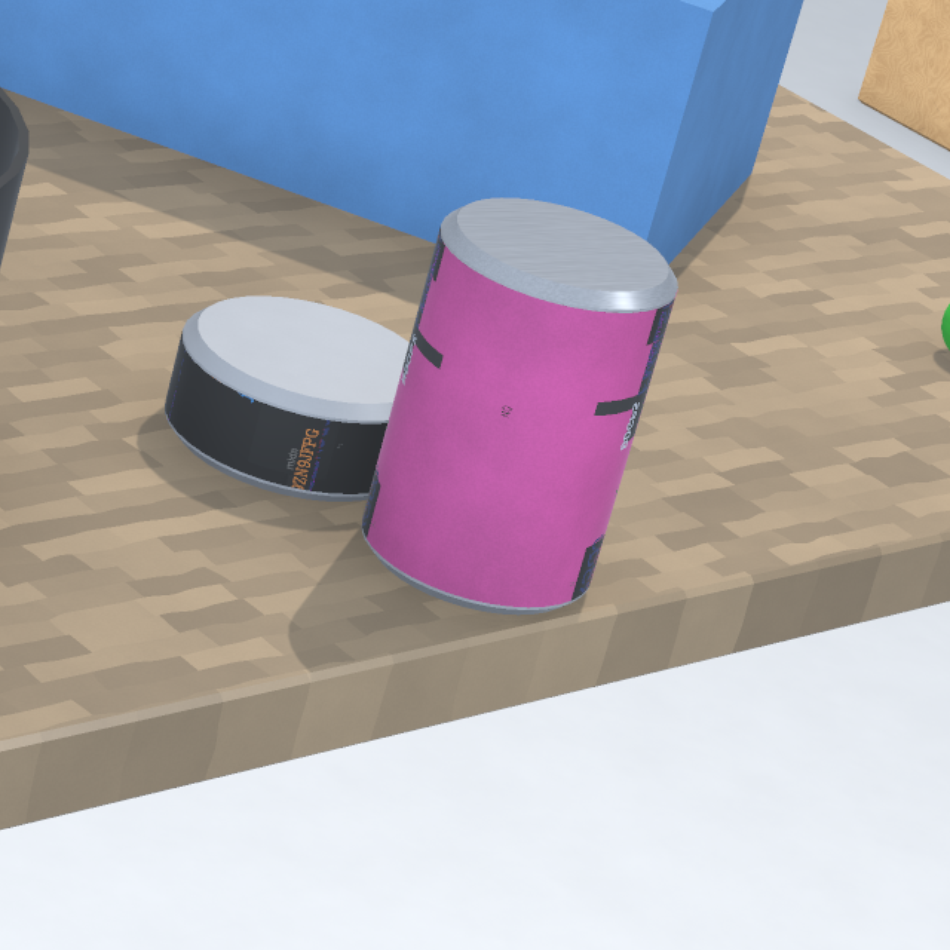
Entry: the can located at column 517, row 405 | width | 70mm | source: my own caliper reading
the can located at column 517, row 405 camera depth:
1092mm
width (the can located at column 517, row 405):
70mm
